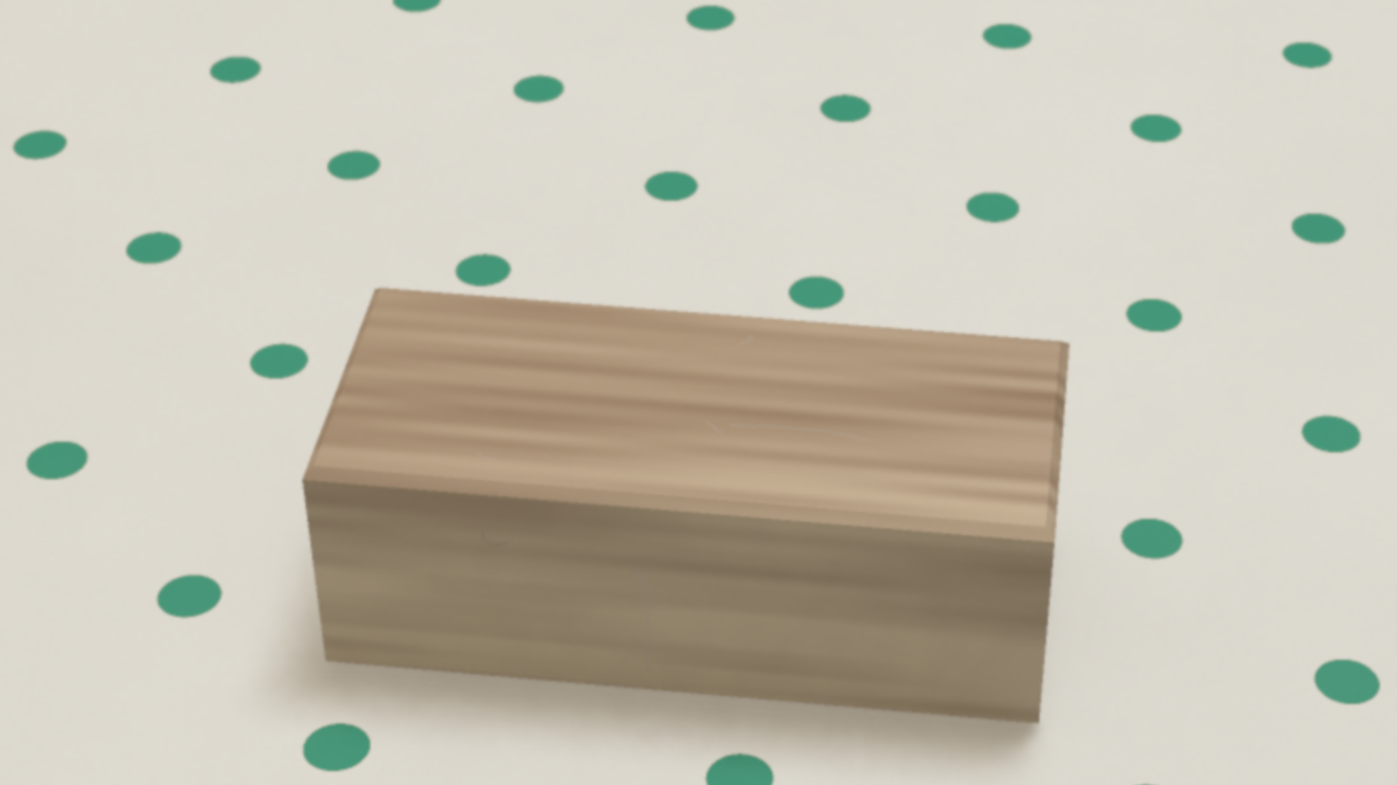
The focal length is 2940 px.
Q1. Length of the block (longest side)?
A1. 0.089 m

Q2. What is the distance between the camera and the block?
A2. 0.346 m

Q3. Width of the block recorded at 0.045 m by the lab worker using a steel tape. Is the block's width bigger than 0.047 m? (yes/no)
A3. no

